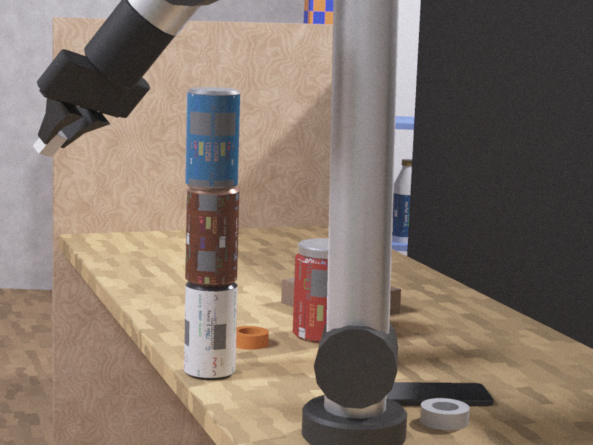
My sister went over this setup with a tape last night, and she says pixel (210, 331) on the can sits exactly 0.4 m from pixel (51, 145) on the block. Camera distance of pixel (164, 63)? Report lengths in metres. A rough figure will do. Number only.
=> 2.9
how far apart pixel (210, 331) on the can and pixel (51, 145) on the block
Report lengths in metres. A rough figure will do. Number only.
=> 0.4
